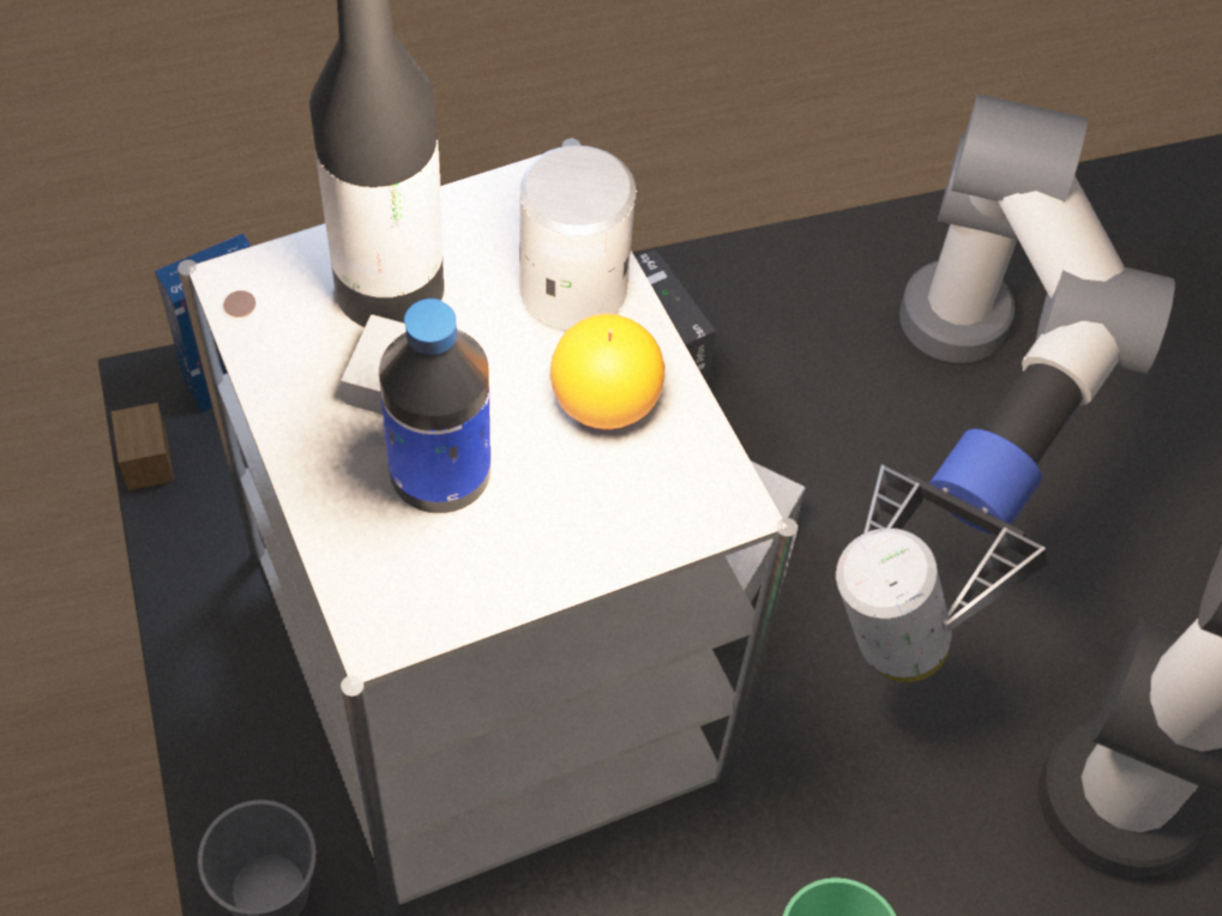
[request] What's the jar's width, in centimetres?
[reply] 6.7
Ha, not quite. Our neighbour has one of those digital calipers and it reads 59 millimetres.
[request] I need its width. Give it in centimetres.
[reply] 5.9
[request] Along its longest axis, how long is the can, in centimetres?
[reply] 10.3
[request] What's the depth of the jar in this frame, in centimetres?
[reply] 115.1
